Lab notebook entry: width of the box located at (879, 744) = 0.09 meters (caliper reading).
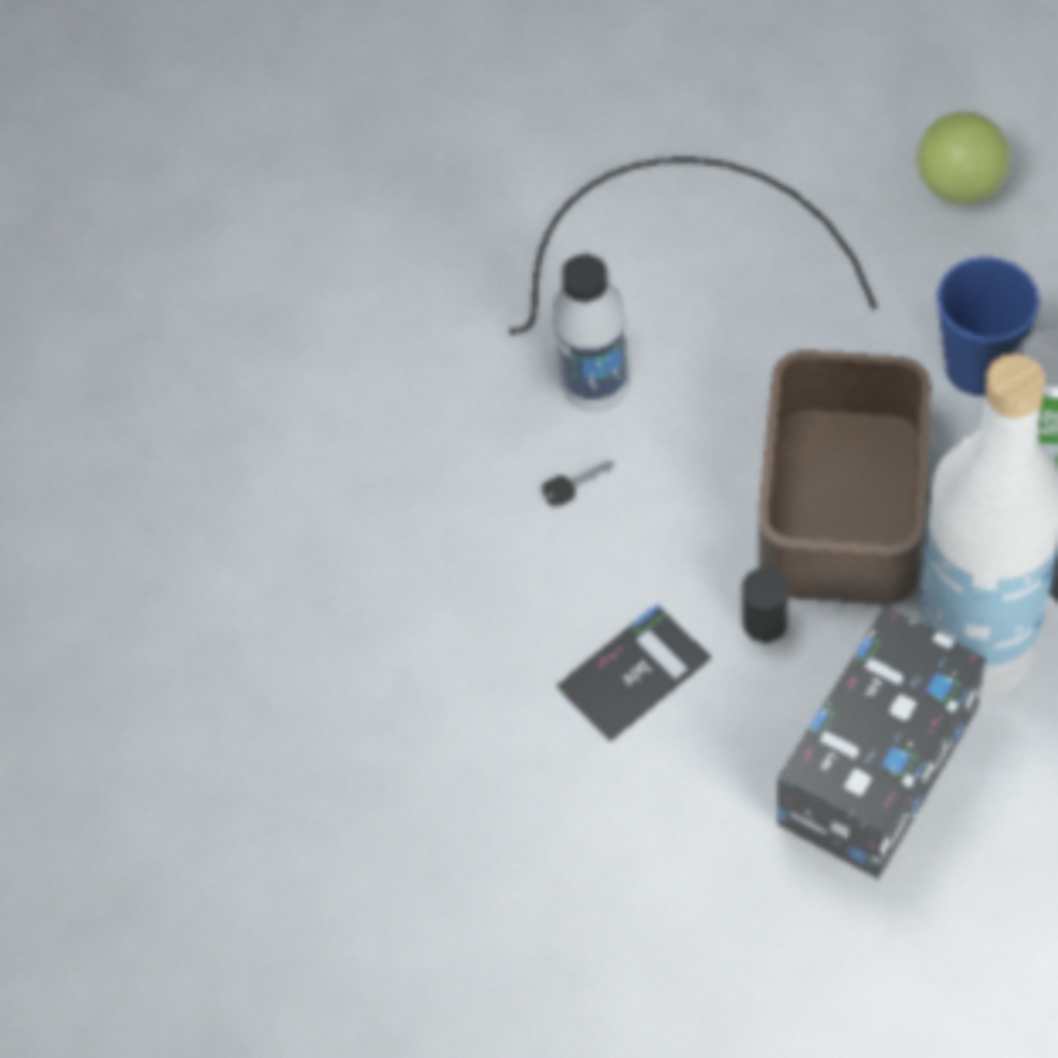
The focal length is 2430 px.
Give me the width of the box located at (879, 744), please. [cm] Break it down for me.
Real size ≈ 9.0 cm (as stated)
There's nothing to calculate: the width is 9.0 cm.
